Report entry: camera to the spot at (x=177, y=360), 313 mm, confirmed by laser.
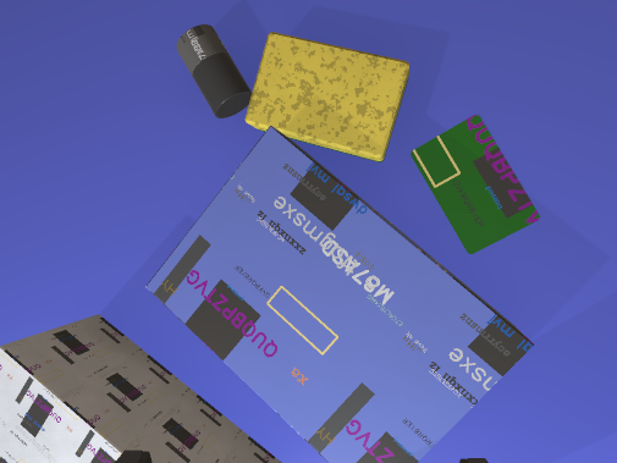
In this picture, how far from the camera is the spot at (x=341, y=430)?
~243 mm
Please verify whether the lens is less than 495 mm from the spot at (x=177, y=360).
Yes
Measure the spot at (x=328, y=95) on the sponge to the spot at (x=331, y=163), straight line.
~44 mm
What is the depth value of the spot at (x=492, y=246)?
~270 mm
